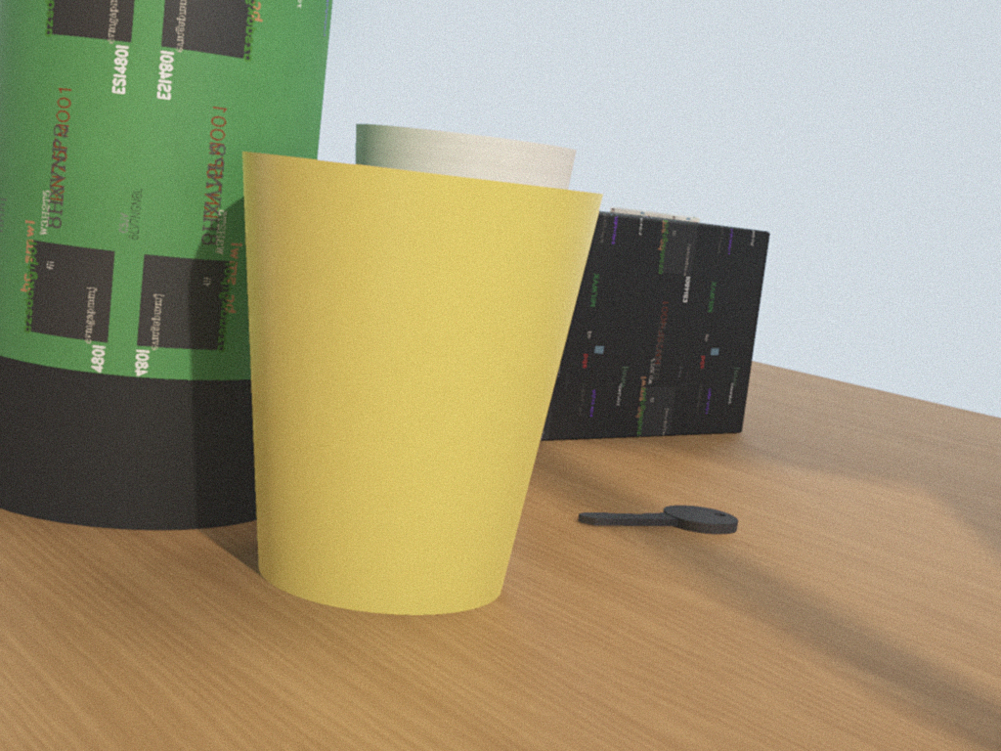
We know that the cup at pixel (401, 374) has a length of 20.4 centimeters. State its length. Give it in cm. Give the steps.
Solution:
Real size = 20.4 cm (given)
No estimate is needed, so the answer is 20.4 cm.
